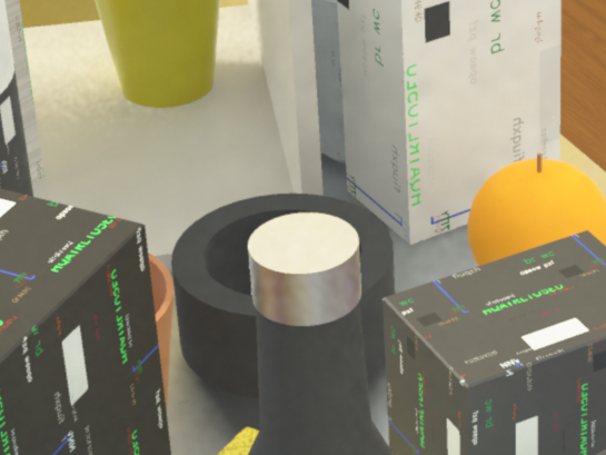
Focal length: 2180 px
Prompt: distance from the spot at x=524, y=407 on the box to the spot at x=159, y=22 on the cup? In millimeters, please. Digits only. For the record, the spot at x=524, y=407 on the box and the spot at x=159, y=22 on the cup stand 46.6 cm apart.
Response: 466

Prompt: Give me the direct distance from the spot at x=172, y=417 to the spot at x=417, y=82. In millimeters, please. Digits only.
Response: 201

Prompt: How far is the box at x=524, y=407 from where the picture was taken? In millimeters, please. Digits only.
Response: 762

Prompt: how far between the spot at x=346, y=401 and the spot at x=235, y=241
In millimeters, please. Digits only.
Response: 460

